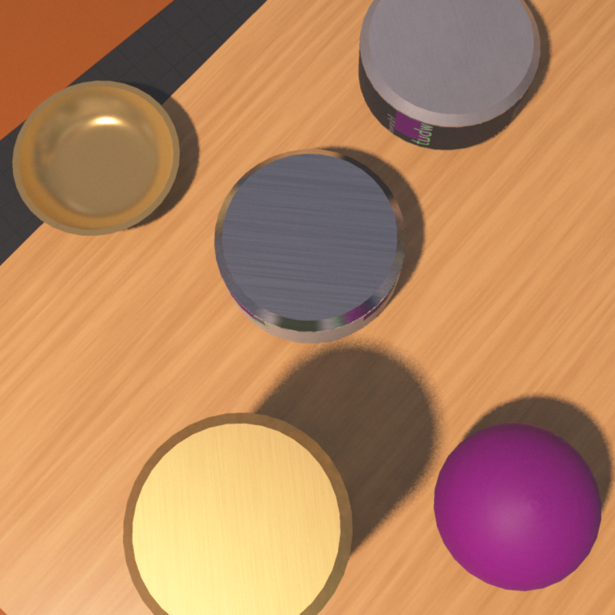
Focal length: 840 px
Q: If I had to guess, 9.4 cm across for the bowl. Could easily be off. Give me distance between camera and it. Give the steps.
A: Actual size ≈ 7.8 cm
Opposite edges: (13, 158), (179, 158)
Size in pixels = 179 - 13 = 166 px
Depth = focal length * actual size / size in pixels = 840 * 7.8 / 166 = 39.5 cm
